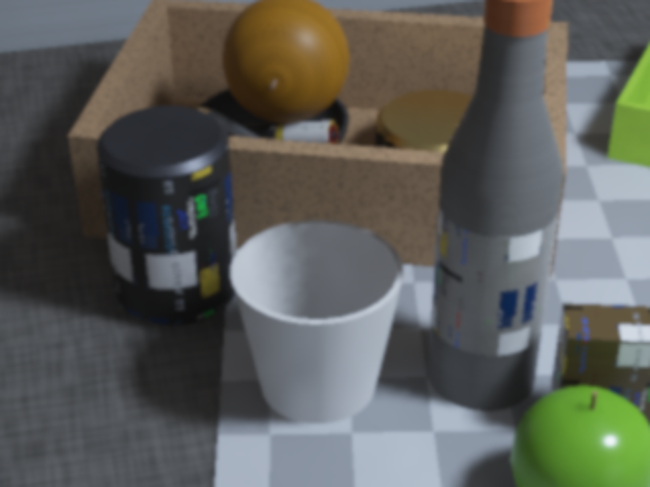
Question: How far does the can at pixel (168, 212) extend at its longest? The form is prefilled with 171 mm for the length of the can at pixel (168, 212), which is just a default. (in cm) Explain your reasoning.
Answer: Depth ≈ 72.1 cm
Endpoints: (160, 106), (173, 324)
Apparent size = √((173 - 160)² + (324 - 106)²) = 218 px
Focal length ≈ 1250 px
Physical size = depth · apparent size / focal length = 72.1 · 218 / 1250 = 12.6 cm
